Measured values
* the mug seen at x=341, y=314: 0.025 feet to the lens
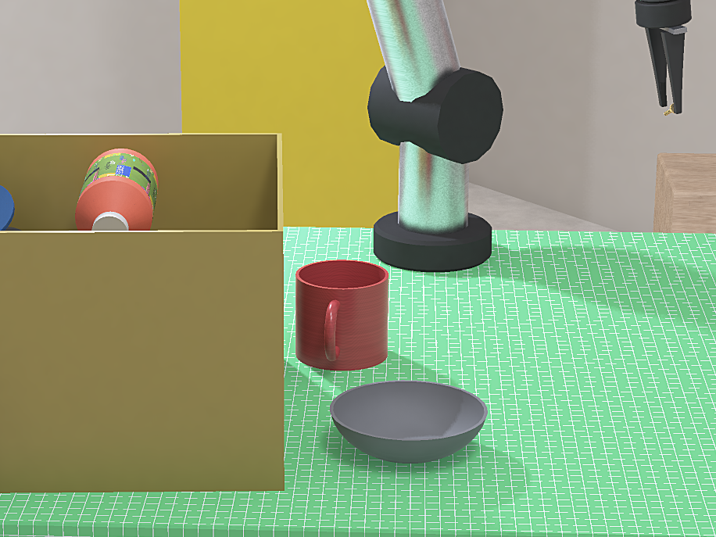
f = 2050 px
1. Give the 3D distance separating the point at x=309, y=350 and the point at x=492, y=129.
1.3 feet
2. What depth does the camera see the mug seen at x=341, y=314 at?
I think there's been a mix-up: it looks like 6.2 feet, not 0.025 feet.
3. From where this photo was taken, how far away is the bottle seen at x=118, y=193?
5.6 feet
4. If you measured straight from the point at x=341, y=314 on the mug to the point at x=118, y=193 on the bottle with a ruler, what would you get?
0.9 feet
